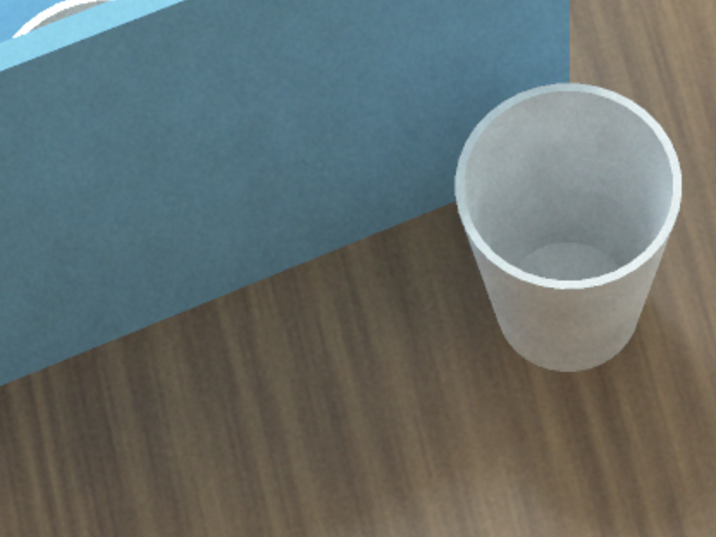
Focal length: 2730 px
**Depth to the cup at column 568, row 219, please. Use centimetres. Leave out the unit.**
103.4

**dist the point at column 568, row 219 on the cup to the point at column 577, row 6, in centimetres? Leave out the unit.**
10.5

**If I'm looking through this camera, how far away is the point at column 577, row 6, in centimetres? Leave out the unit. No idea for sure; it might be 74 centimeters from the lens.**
109.4

